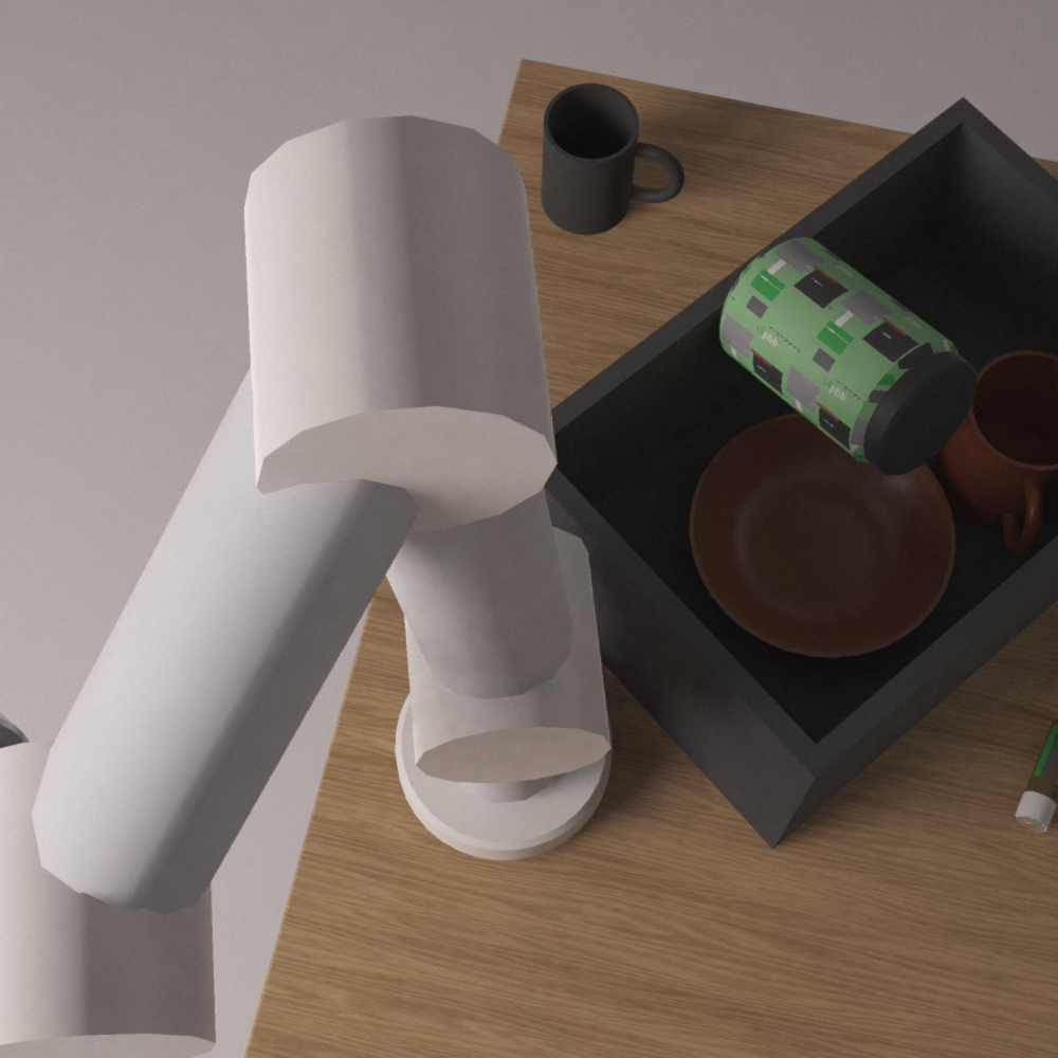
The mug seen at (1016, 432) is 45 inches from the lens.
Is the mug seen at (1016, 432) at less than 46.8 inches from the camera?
Yes.
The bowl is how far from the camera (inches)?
The camera is 43.8 inches from the bowl.
